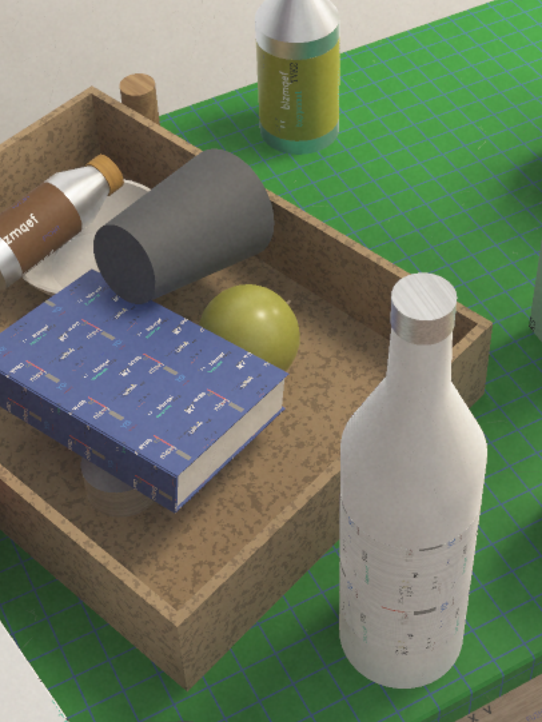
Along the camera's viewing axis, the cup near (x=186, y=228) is 926 mm out.
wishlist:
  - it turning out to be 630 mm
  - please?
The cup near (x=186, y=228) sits 926 mm from the camera.
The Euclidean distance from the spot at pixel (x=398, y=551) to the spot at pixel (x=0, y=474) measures 267 mm.
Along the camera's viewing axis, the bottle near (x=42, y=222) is 982 mm out.
